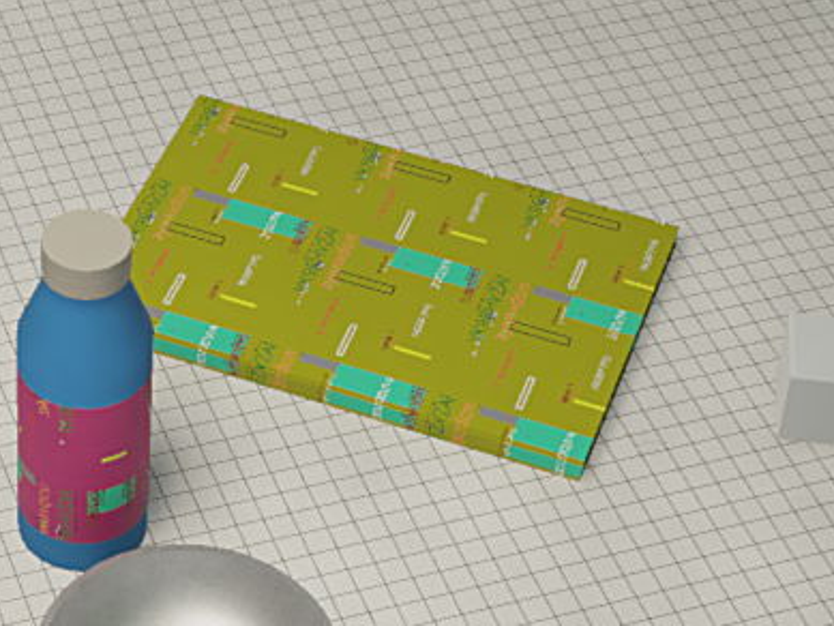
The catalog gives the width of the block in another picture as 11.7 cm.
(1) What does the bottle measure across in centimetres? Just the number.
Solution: 4.5
